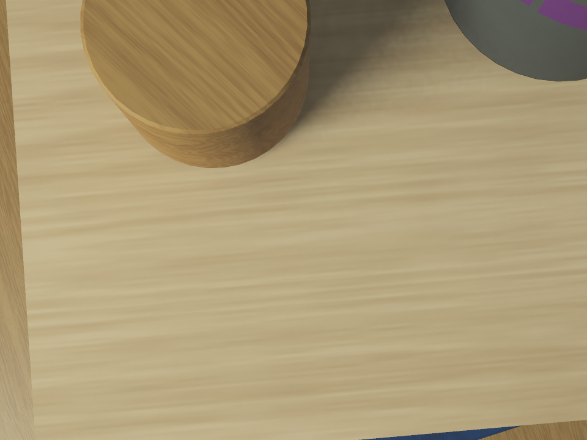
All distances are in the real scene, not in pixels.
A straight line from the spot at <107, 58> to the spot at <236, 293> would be 3.2 inches long.
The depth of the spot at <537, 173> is 12.6 inches.
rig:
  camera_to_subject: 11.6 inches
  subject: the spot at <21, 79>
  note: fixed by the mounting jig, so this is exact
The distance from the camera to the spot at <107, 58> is 9.5 inches.
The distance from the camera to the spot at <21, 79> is 11.6 inches.
